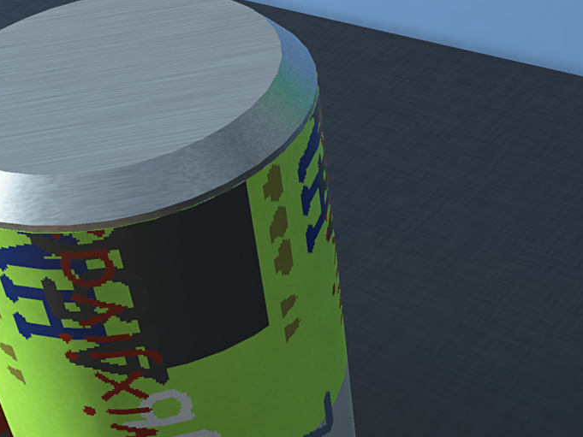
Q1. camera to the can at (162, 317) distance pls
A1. Looks like 131 millimeters.

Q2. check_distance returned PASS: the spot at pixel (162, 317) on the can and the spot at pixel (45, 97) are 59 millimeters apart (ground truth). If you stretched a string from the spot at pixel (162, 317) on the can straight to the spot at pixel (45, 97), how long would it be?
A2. I'll go with the given 59 millimeters.

